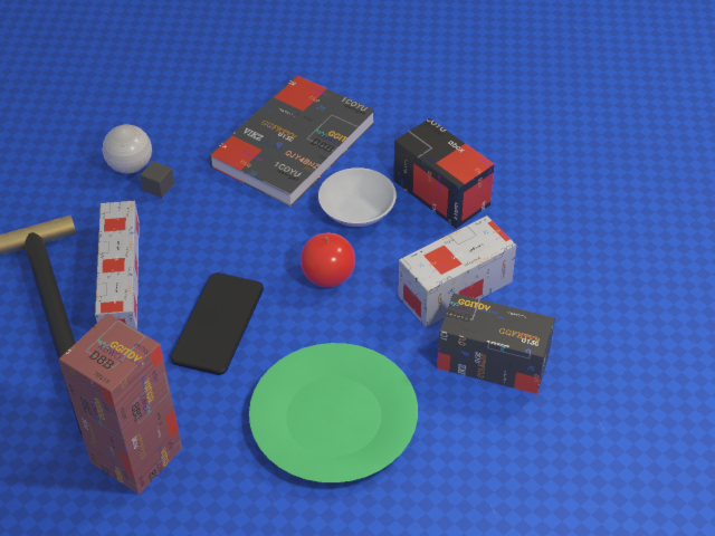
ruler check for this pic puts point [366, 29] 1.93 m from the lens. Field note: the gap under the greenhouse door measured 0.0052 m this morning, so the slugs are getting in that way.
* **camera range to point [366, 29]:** 1.93 m
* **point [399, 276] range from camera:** 1.54 m
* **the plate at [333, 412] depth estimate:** 1.45 m
